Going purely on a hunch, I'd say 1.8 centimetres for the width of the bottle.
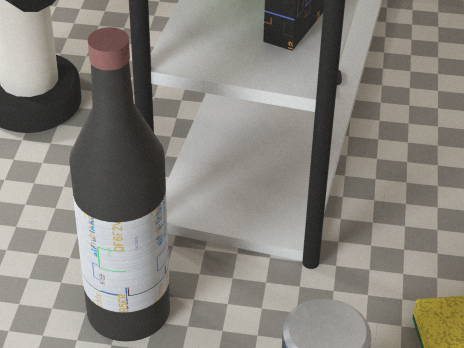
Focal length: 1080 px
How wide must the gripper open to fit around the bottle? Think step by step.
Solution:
Depth ~ 85.8 cm
Opposite edges: (72, 187), (165, 181)
Apparent size = sqrt((165 - 72)**2 + (187 - 181)**2) = 93 px
True size = depth * apparent size / focal length = 85.8 * 93 / 1080 = 7.4 cm
